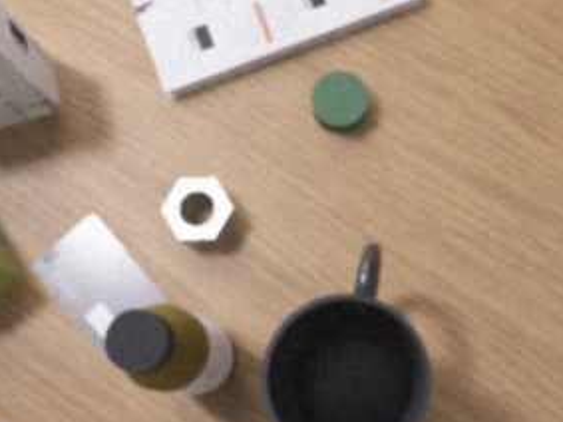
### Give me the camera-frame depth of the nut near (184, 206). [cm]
45.2

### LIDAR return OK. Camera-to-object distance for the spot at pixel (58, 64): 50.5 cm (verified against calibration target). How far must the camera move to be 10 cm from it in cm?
40.5

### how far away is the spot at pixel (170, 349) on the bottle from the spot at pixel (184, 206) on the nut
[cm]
14.7

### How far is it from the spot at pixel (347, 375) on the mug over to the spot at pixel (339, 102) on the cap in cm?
17.5

